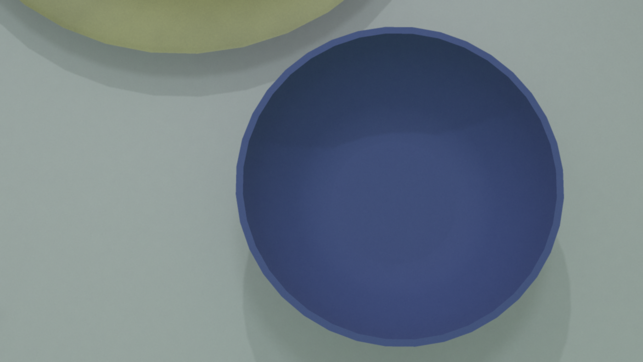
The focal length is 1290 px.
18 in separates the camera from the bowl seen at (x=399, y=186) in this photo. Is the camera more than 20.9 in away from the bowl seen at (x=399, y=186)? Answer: no
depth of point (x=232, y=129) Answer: 18.3 in
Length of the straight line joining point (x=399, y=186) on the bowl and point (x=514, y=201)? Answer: 1.6 in
